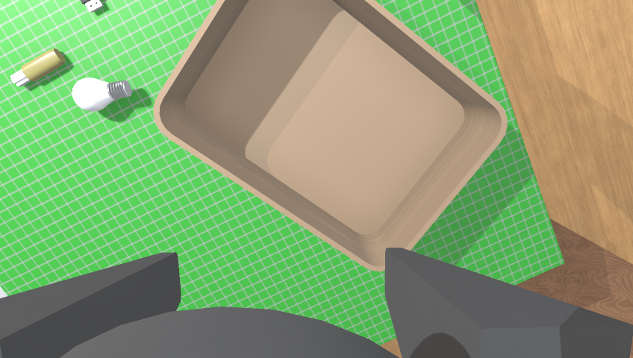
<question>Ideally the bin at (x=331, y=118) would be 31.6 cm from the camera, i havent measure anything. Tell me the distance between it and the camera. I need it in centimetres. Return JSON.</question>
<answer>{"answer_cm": 42.6}</answer>
